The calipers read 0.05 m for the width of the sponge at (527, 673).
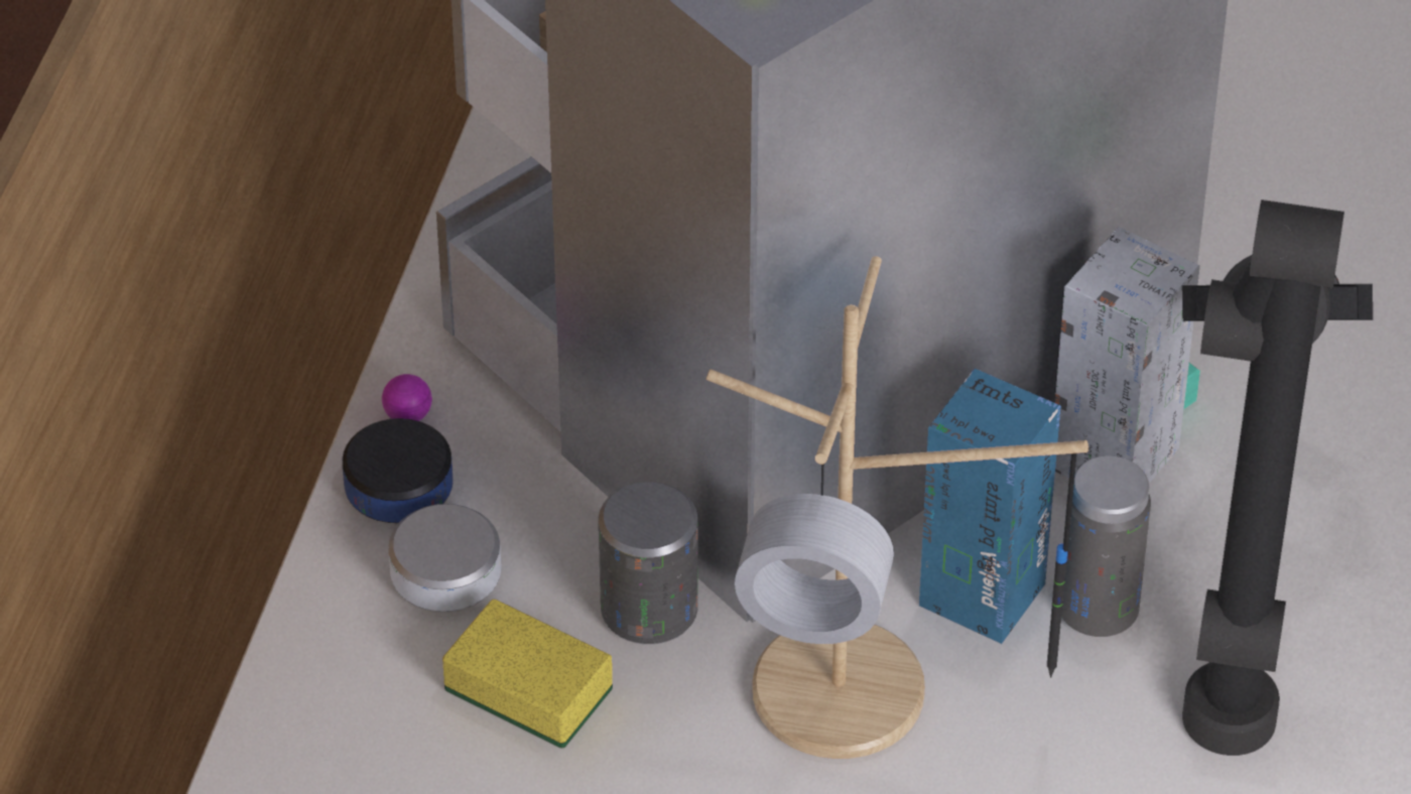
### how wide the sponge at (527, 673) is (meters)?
0.05 m.

